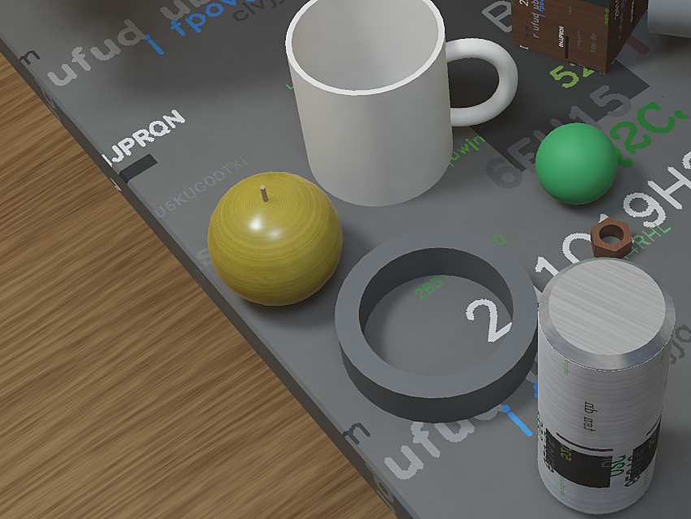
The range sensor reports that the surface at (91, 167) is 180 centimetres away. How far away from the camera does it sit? 180 centimetres
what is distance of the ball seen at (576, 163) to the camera 62.9 centimetres
